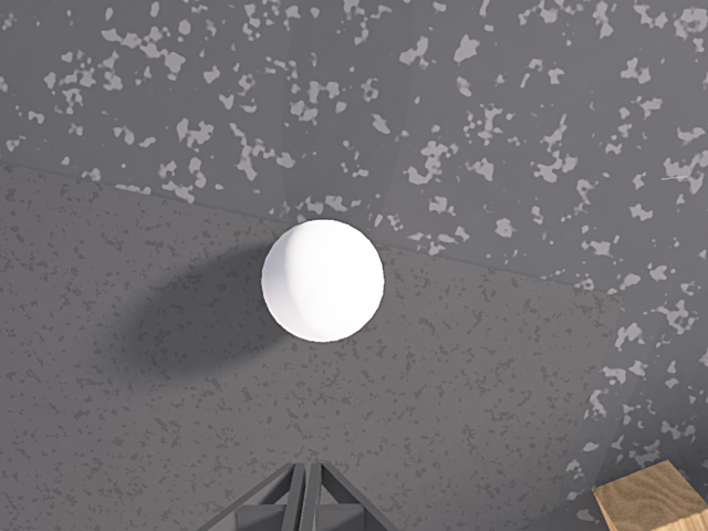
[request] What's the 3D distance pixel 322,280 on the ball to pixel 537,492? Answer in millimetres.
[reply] 133 millimeters
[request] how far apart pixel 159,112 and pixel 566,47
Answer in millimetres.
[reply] Close to 139 millimeters.
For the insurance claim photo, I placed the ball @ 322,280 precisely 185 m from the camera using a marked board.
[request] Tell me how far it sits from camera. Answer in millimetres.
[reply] I think there's been a mix-up: it looks like 185 millimeters, not 185 m.
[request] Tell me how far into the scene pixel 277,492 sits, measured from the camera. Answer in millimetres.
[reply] It's roughly 102 millimeters from the lens.
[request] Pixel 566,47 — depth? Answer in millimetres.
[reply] I'd say 206 millimeters.
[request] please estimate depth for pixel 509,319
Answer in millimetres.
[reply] It's about 229 millimeters away.
